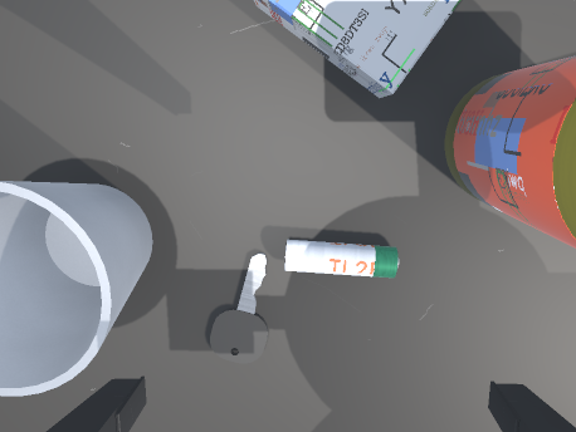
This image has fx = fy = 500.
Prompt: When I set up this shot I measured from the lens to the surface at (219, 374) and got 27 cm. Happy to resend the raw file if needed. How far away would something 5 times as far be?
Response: 135 cm.

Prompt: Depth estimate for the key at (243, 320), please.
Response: About 25.9 cm.

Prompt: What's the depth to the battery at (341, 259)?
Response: About 23.8 cm.

